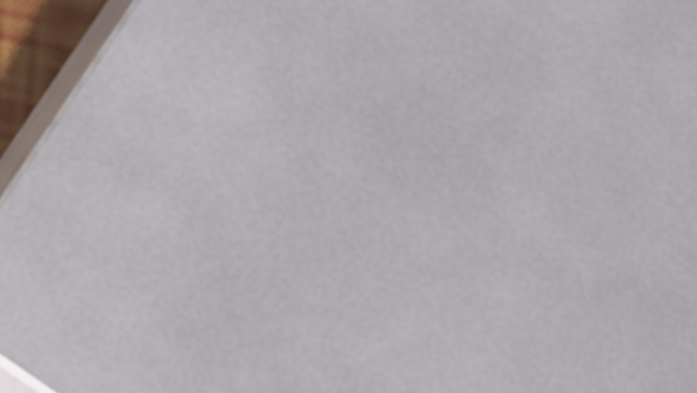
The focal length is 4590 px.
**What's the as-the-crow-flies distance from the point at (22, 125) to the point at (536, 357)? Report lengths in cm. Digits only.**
10.8

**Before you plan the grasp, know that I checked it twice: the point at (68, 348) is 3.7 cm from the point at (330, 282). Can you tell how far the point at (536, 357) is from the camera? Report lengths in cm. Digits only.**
57.9

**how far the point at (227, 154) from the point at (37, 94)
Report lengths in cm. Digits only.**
9.2

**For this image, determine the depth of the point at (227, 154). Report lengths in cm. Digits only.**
57.4

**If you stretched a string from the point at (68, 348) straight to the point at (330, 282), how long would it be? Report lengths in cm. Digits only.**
3.7

